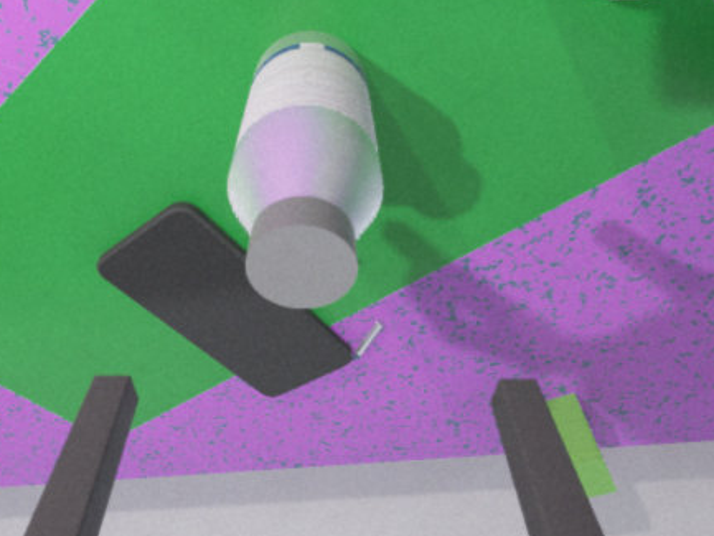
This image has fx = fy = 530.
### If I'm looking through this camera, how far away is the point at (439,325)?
Close to 33.9 cm.

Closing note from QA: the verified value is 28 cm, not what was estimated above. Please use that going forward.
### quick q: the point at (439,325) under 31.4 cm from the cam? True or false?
true

